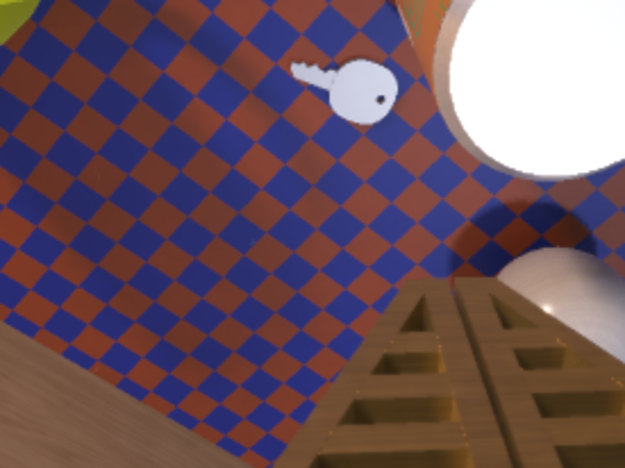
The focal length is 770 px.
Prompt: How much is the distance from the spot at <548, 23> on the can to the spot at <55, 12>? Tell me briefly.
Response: About 0.197 metres, straight-line.

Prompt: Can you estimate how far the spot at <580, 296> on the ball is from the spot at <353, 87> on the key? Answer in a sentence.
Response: I get 0.126 metres.

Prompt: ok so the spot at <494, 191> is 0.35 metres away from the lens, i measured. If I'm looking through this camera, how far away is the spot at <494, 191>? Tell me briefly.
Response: 0.35 metres.

